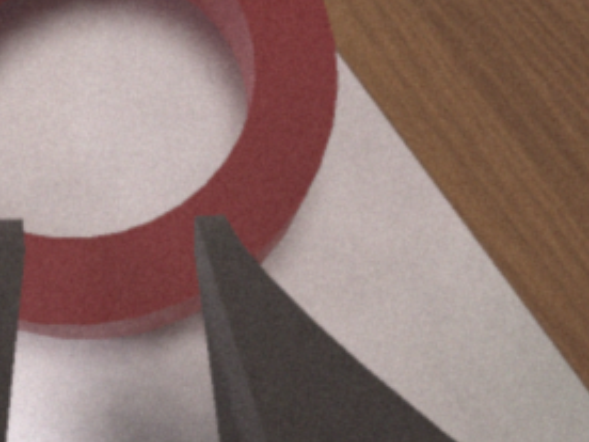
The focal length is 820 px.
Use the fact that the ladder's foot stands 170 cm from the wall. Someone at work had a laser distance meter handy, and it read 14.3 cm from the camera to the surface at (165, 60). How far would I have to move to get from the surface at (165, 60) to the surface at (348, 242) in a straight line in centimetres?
4.5 cm
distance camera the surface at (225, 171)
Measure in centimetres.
12.1 cm
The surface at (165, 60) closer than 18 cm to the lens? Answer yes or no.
Yes
